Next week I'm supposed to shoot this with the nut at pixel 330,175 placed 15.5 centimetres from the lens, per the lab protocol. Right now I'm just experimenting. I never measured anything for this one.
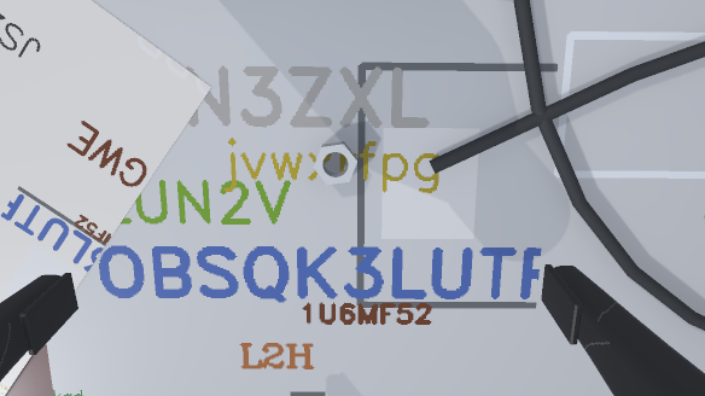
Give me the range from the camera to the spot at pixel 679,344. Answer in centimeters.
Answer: about 20.2 centimetres
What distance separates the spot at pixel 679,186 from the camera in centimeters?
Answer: about 18.8 centimetres
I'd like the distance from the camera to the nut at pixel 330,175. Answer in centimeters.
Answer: about 18.1 centimetres
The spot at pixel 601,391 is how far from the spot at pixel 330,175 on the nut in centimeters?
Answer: about 13.3 centimetres
